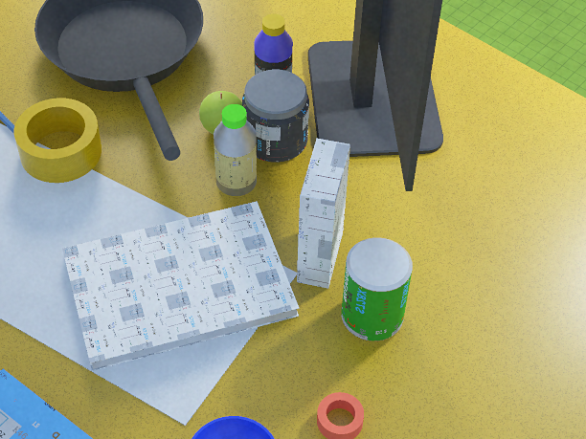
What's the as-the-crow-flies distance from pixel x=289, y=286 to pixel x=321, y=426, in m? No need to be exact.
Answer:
~0.2 m
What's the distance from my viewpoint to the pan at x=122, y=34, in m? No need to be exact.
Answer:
~1.6 m
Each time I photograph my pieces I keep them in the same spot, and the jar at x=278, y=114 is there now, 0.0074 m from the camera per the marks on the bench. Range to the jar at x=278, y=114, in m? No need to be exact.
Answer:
About 1.4 m, going by the photo. Is 0.0074 m a typo?
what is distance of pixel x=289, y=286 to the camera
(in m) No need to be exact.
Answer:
~1.3 m
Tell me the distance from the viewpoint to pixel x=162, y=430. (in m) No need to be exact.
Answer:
~1.2 m
